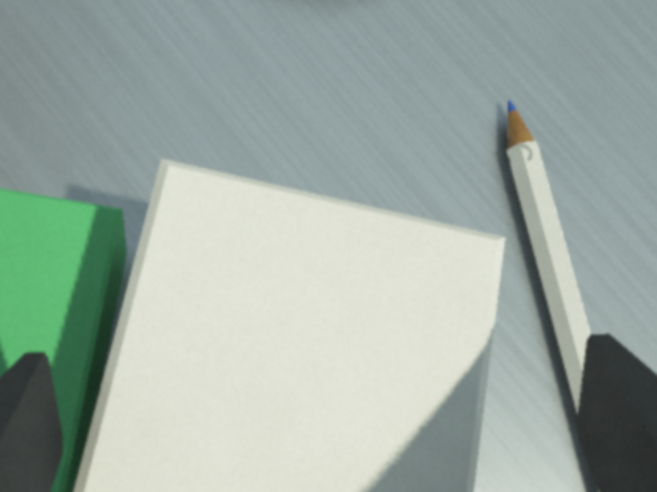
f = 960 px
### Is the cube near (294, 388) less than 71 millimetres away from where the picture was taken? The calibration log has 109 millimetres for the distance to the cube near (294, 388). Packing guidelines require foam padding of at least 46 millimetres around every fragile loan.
No.

